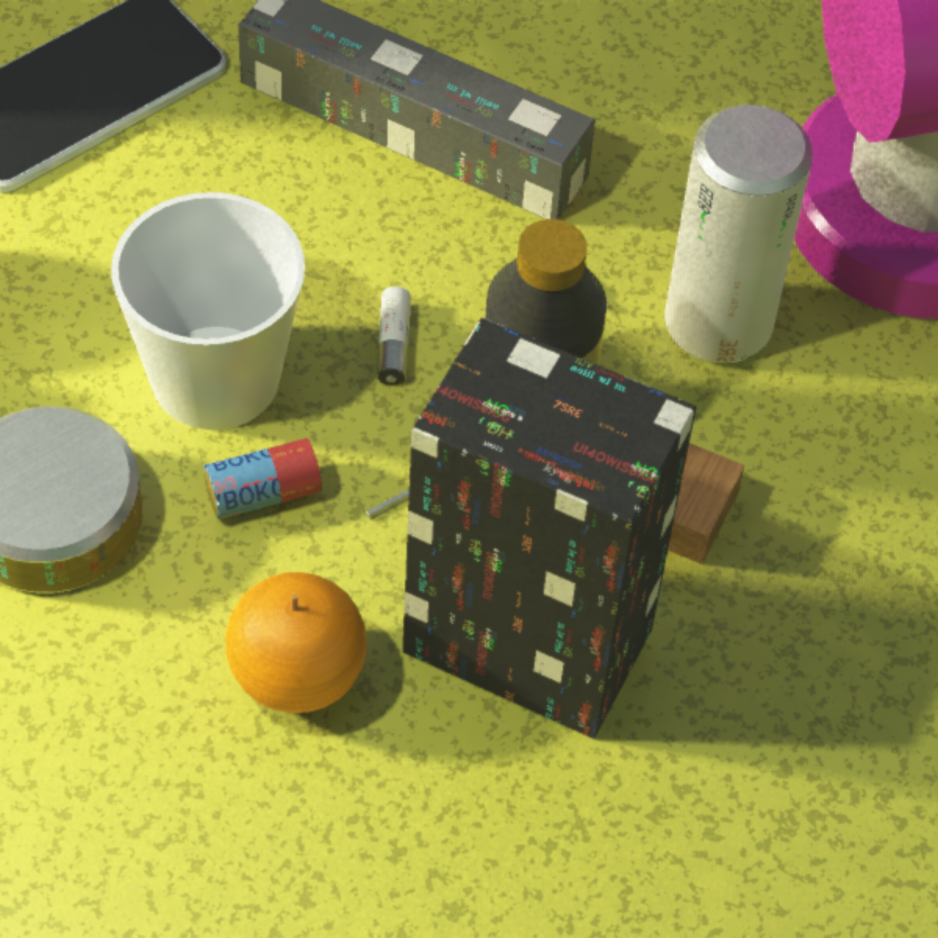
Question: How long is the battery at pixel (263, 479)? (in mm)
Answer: approximately 51 millimeters

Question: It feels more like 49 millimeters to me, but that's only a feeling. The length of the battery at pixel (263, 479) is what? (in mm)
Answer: approximately 51 millimeters

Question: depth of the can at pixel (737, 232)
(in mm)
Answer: approximately 1169 millimeters

